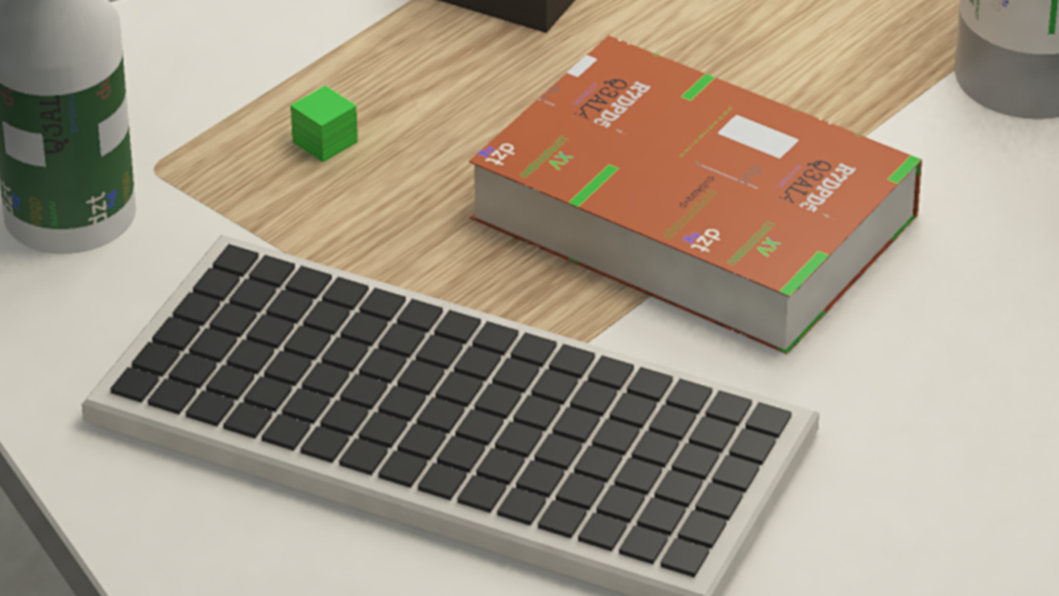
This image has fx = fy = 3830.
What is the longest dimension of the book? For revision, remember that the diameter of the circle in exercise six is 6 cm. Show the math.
Distance: about 180.9 cm
Edge pixels: (522, 114), (872, 264)
Size in pixels = sqrt((872 - 522)^2 + (264 - 114)^2) = 381 px
Real size = distance * size in pixels / focal length = 180.9 * 381 / 3830 = 18.0 cm
